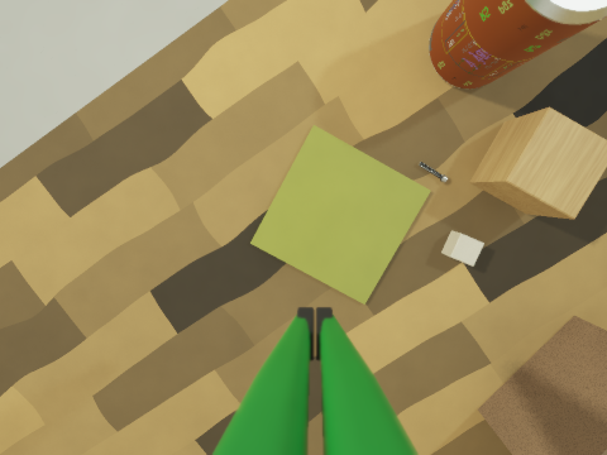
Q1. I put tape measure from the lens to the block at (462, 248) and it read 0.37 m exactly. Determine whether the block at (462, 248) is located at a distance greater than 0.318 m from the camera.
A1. yes

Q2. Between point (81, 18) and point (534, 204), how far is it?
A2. 1.703 m

